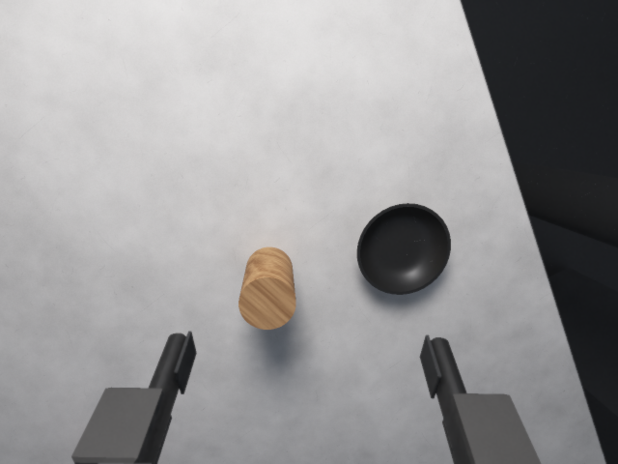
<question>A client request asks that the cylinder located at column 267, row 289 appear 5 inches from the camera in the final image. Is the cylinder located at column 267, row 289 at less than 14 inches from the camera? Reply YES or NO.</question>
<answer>YES.</answer>
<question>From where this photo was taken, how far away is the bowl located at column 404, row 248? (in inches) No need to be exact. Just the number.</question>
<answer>14</answer>
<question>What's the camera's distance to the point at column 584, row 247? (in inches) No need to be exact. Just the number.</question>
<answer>55</answer>
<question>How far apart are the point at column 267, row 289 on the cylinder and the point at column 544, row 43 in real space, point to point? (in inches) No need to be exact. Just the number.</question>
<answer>53</answer>
